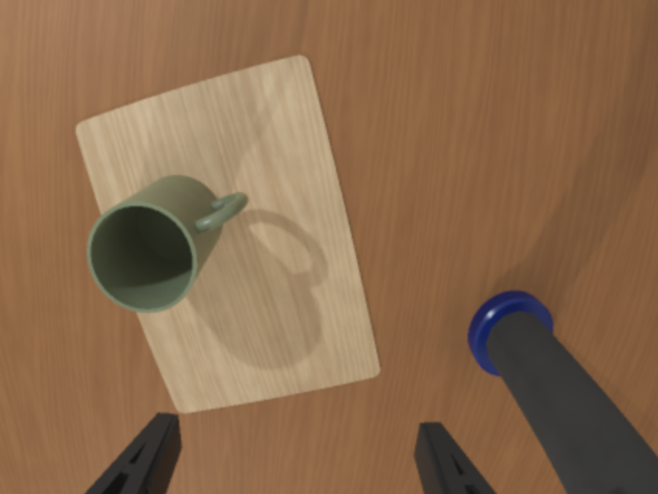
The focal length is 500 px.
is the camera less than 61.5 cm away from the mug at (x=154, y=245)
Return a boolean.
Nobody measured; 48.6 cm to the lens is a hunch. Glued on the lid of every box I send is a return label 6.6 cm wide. True.
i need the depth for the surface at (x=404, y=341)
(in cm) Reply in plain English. Approximately 48.8 cm.
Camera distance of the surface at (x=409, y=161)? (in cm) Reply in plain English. 43.5 cm from the camera.
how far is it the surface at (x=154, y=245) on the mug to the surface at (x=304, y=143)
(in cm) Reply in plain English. I'd say 16.7 cm.
